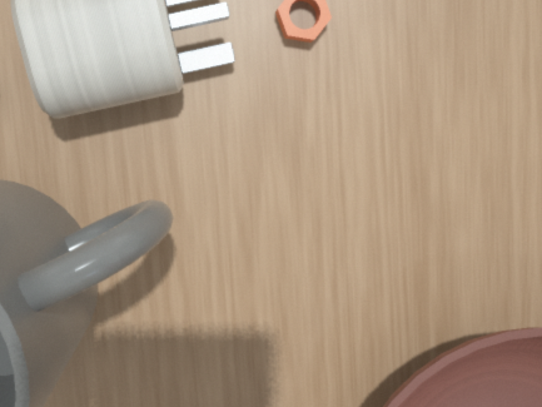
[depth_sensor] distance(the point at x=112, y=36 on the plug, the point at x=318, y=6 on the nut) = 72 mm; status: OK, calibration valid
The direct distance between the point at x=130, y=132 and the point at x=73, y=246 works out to 48 mm.
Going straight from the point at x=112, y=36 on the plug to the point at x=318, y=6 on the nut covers 72 mm.
